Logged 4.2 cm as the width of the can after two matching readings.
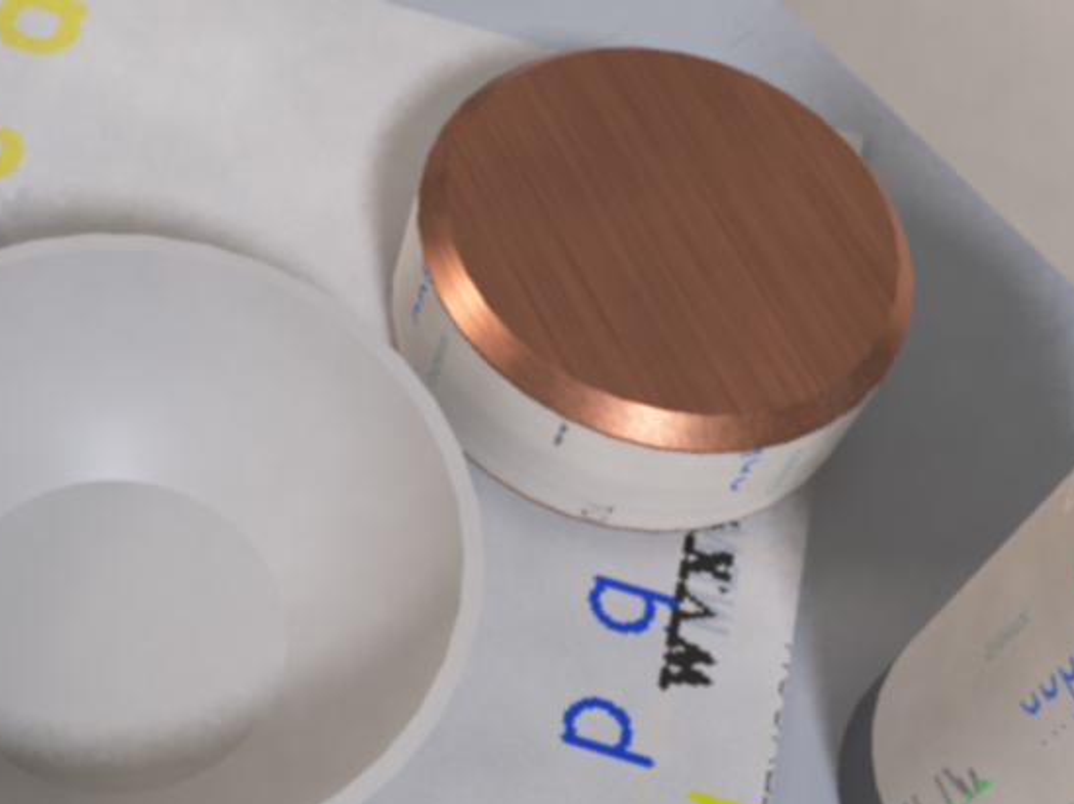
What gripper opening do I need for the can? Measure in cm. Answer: 4.2 cm
